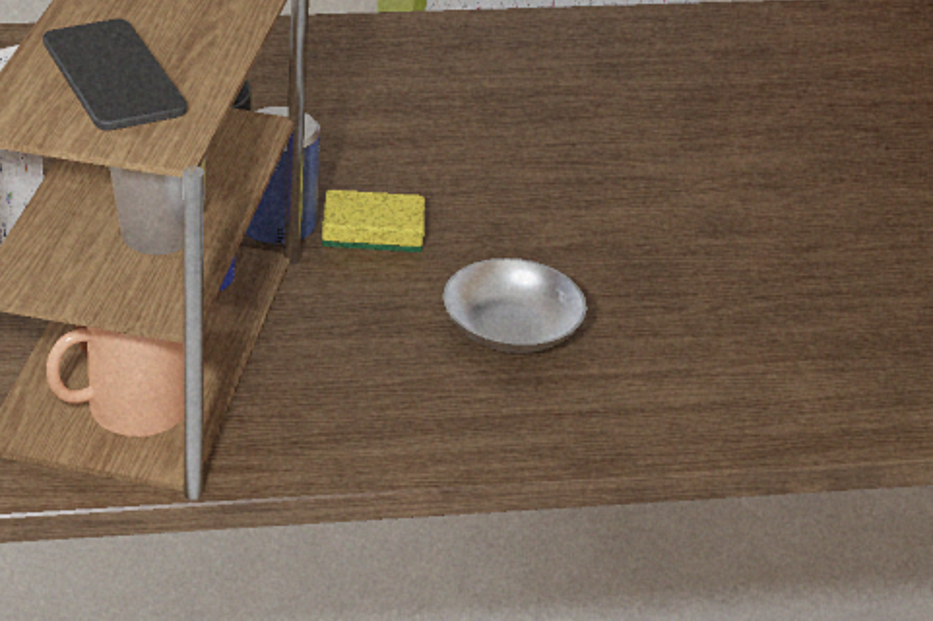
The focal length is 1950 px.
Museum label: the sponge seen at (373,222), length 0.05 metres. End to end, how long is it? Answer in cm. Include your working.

Physical size ≈ 5.0 cm (your figure)
There's nothing to calculate: the length is 5.0 cm.
